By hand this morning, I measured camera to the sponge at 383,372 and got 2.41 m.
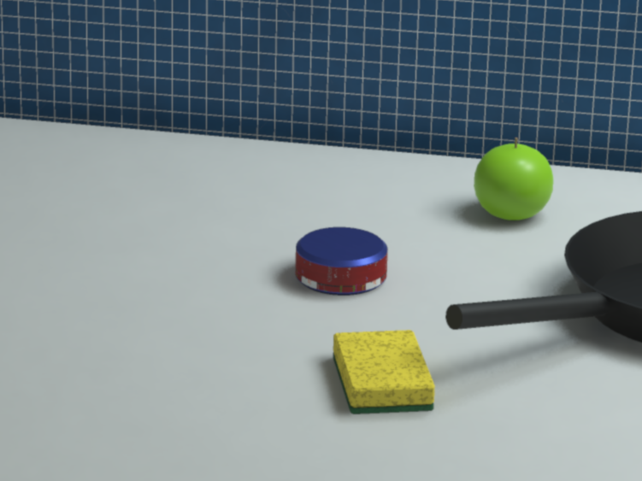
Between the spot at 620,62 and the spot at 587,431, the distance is 0.72 m.
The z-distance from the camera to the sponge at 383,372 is 2.41 m.
